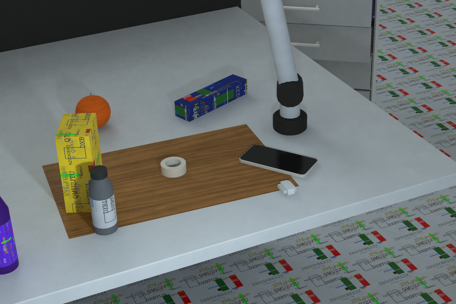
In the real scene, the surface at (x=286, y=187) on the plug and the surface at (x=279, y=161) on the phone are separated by 0.11 meters, point to point.
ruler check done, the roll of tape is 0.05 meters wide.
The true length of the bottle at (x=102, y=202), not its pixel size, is 0.13 meters.
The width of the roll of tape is 0.05 meters.
